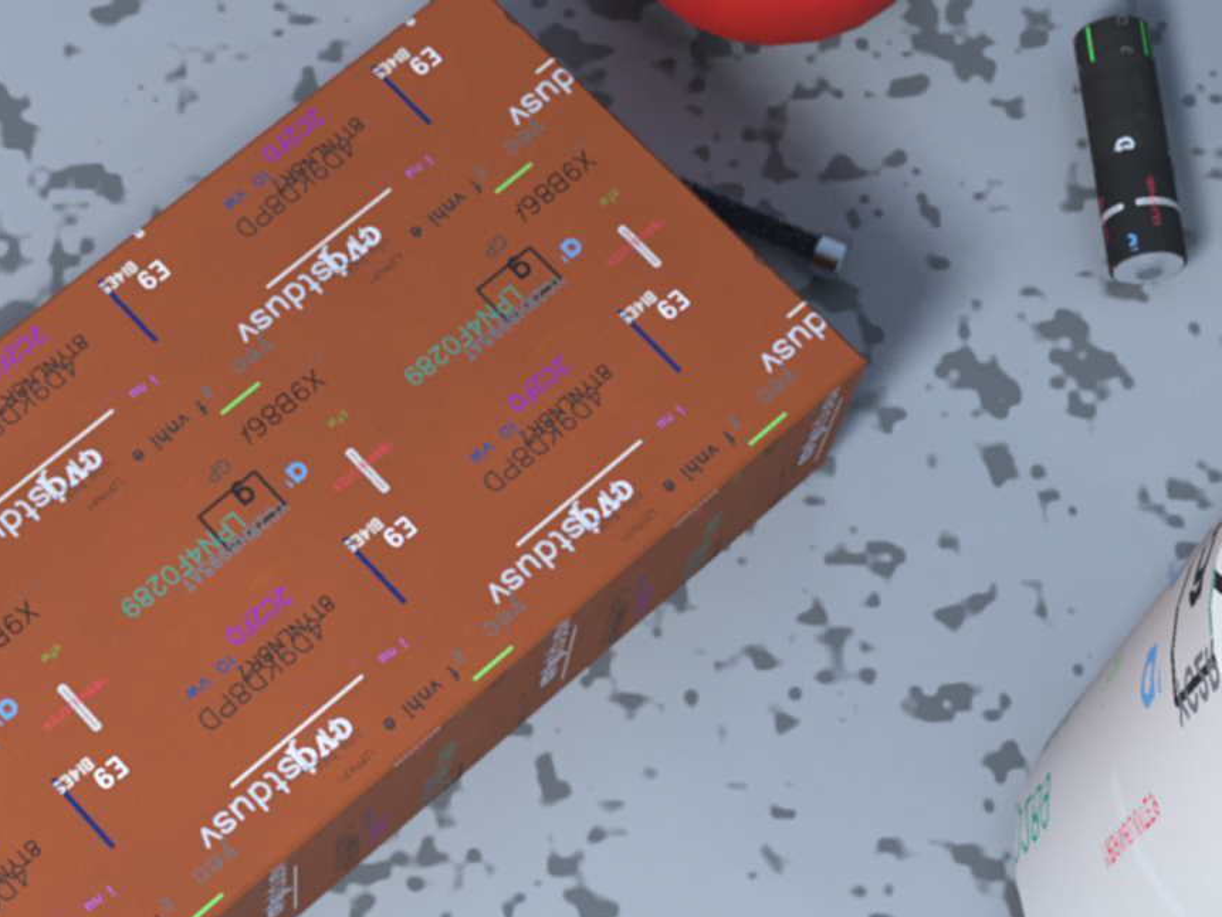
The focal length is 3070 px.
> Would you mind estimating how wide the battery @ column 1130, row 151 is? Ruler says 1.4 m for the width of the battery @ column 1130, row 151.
Roughly 1.4 centimeters. The 1.4 m figure must have the wrong number or unit.
